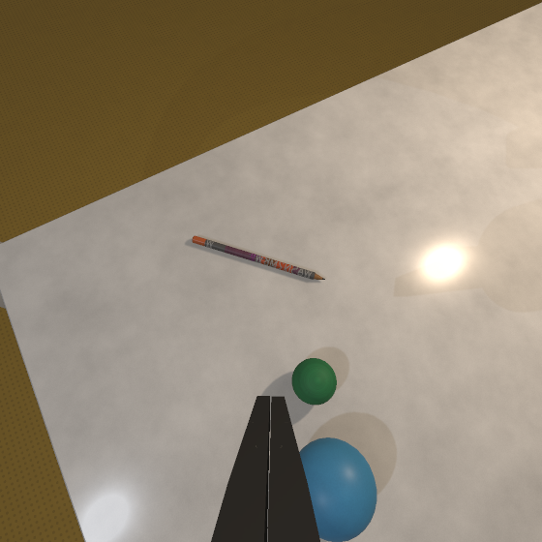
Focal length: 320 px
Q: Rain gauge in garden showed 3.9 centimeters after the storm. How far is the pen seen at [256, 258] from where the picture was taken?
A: About 34.2 centimeters
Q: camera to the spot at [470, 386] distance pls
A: About 31.2 centimeters
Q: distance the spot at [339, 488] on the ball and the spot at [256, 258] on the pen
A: About 21 centimeters
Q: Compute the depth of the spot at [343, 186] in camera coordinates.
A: About 38.5 centimeters
